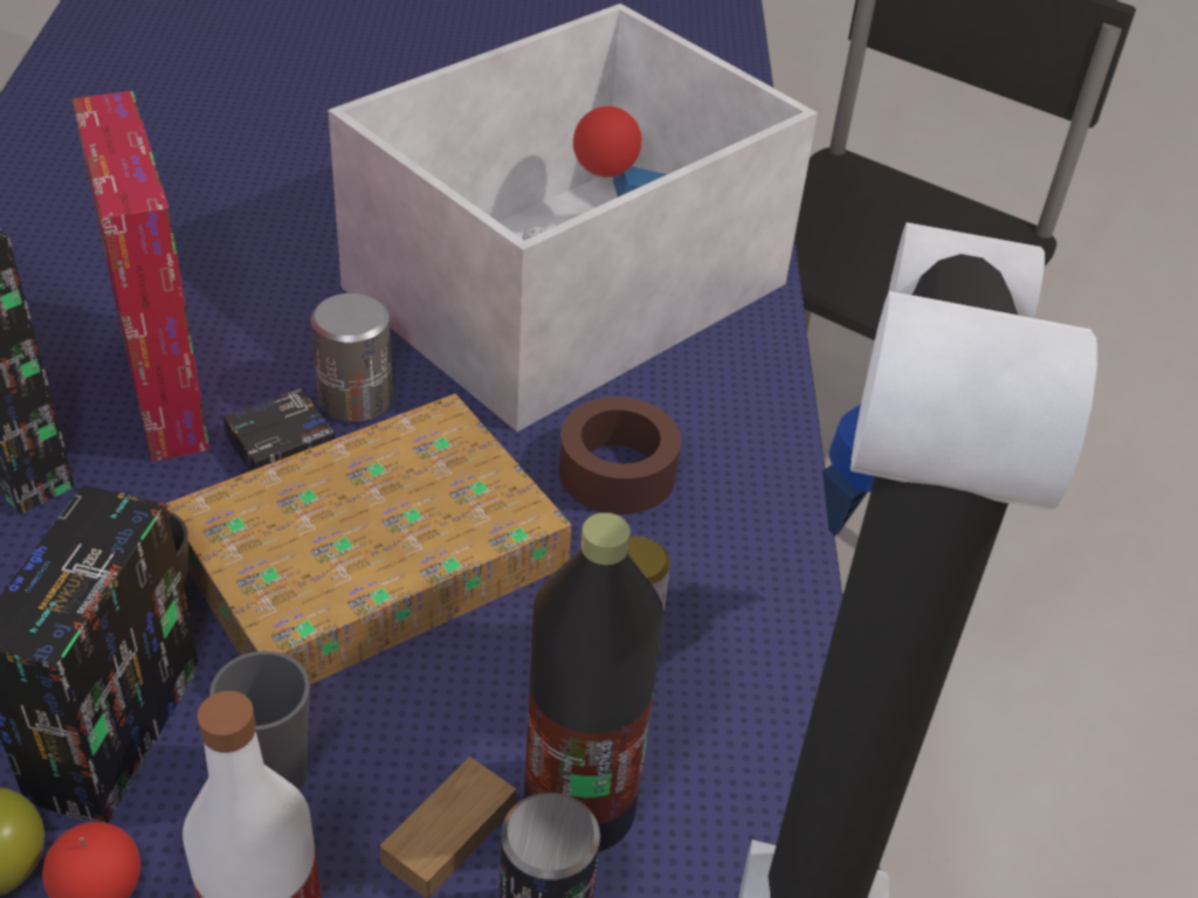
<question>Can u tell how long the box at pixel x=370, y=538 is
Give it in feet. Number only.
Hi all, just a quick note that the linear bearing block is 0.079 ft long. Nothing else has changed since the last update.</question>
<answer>1</answer>
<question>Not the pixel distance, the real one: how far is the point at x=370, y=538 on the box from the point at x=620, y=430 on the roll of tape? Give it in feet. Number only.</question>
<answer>1</answer>
